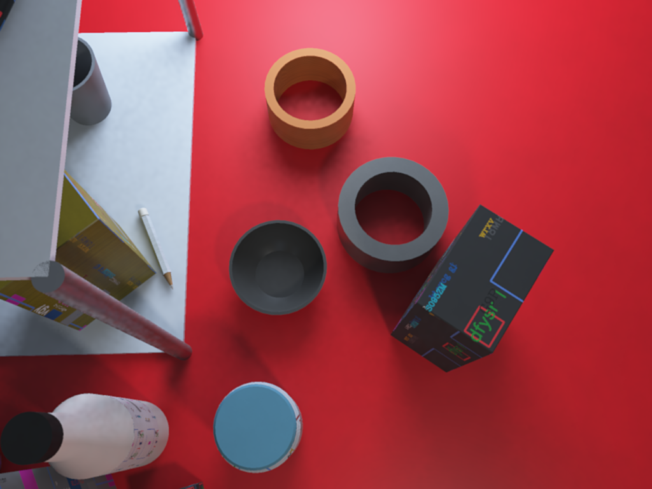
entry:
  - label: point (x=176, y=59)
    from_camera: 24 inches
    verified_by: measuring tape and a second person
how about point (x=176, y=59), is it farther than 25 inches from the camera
no

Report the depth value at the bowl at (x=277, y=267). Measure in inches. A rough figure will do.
22

